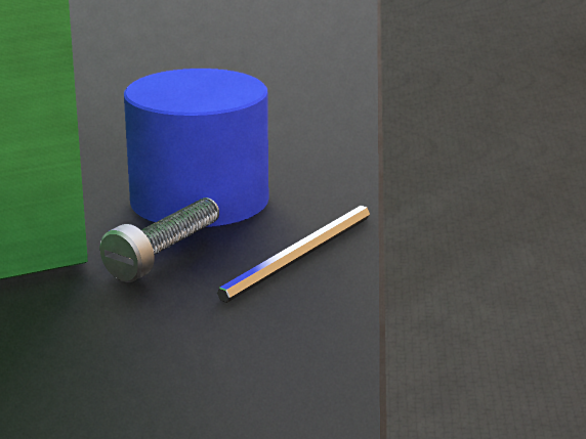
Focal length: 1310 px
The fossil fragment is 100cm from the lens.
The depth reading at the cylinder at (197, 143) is 47.2cm.
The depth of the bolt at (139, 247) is 43.7cm.
